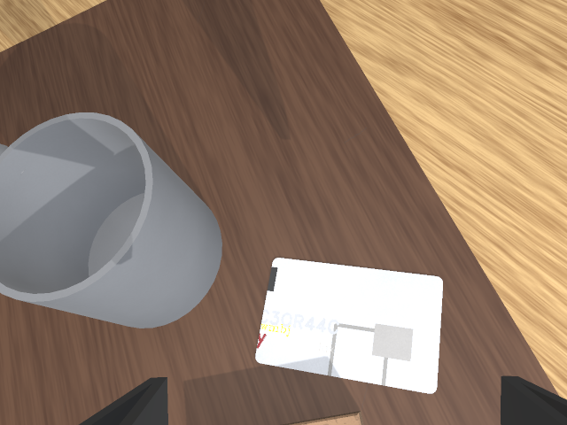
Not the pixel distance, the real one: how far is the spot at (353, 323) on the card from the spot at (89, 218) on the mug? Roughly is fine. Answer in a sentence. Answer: The straight-line distance between the spot at (353, 323) on the card and the spot at (89, 218) on the mug is 0.16 m.
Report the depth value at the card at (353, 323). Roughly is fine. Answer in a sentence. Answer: Seen from the camera, the card at (353, 323) lies at a depth of 0.22 m.
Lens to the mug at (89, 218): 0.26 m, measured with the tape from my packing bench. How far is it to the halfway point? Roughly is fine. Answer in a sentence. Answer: That would be 0.13 m.
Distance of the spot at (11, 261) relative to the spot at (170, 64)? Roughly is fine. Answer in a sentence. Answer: In the real scene, the spot at (170, 64) and the spot at (11, 261) are separated by 0.17 m, point to point.
